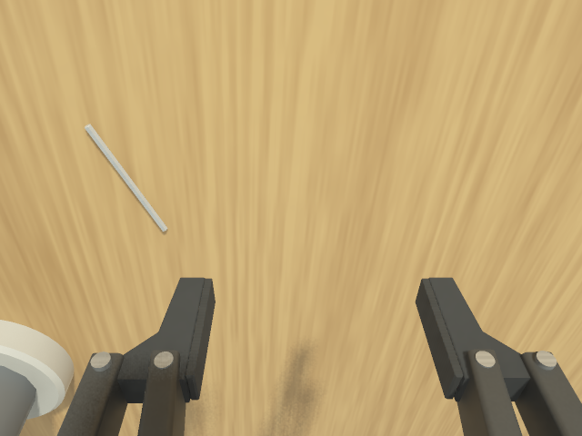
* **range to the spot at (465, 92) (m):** 0.191
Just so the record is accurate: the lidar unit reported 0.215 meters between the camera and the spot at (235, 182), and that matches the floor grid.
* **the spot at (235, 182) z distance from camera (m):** 0.215
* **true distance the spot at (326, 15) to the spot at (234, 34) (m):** 0.037
